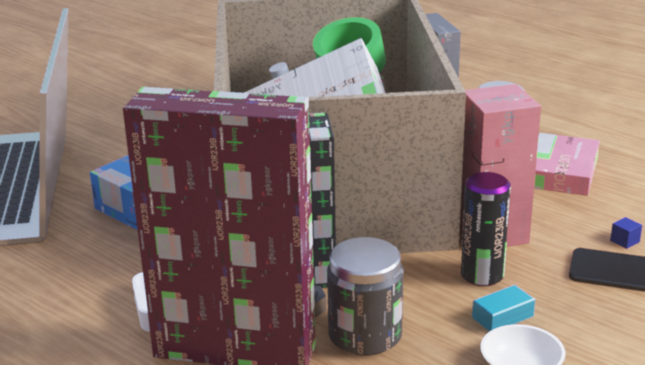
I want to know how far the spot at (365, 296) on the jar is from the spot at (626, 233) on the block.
I get 0.411 m.
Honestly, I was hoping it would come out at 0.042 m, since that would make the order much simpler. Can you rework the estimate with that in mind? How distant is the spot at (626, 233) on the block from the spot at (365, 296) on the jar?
It comes to 0.411 m.
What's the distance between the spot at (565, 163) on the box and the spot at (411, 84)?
Close to 0.272 m.
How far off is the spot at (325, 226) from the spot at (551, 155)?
Estimated: 0.442 m.
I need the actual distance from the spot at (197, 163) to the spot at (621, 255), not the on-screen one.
I'd say 0.583 m.
